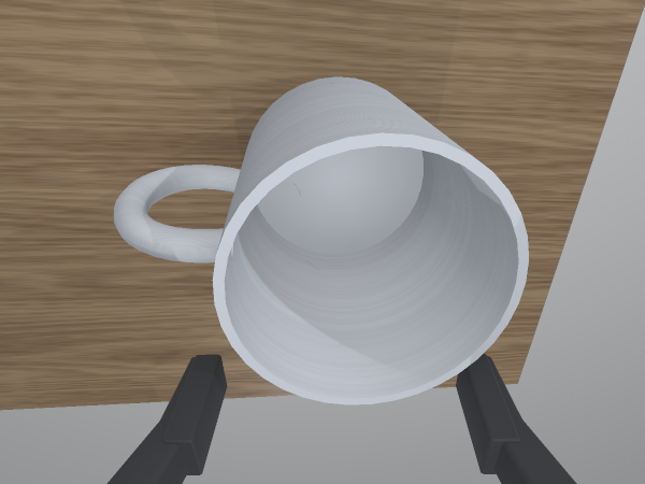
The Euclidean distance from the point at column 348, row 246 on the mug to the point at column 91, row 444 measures 176.6 cm.
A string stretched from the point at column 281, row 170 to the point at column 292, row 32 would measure 10.6 cm.
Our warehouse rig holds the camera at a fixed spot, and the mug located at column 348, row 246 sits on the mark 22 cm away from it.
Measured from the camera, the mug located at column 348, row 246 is 22 cm away.
